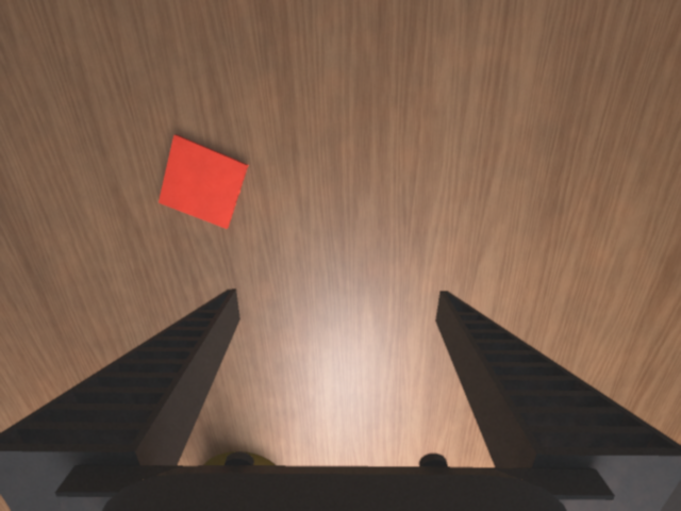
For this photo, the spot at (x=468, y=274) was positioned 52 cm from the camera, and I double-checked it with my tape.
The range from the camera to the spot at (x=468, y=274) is 52 cm.
